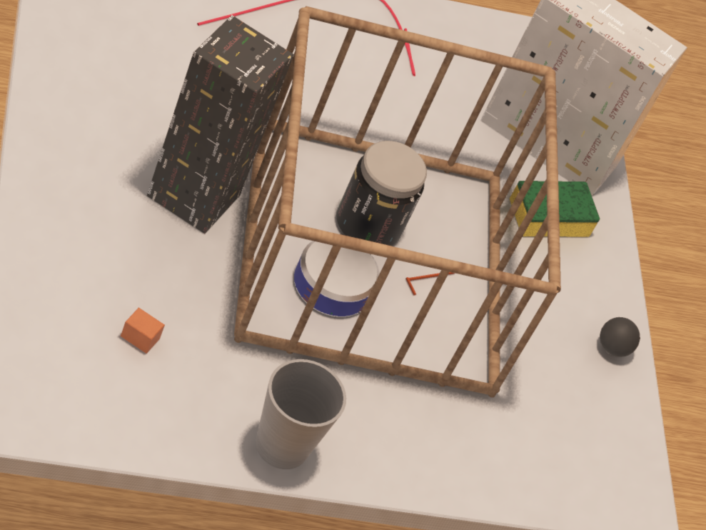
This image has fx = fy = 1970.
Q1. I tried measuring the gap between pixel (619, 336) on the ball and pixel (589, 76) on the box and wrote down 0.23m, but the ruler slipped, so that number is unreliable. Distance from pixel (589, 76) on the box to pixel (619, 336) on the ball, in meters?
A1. 0.29m

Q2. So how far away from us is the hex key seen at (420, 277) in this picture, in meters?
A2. 2.1m

